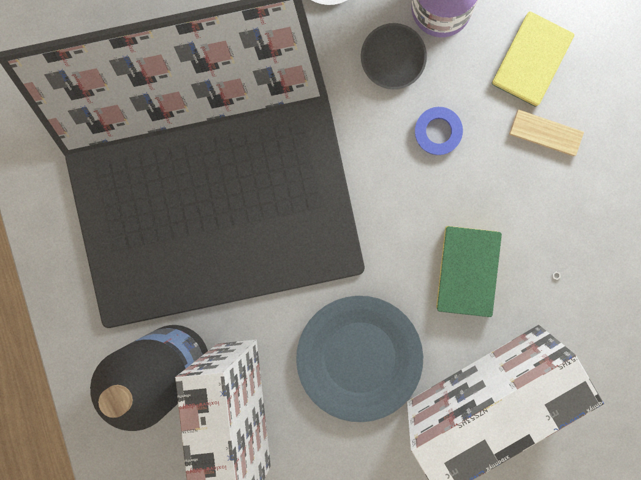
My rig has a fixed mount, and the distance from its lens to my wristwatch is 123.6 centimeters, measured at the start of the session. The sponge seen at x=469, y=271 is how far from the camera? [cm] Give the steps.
True span ≈ 10.5 cm
Edges: (464, 314), (473, 229)
Span in the image = √((473 - 464)² + (314 - 229)²) = 85 px
Focal length ≈ 1140 px
Distance = focal length · true span / span in the image = 1140 · 10.5 / 85 = 140.8 cm
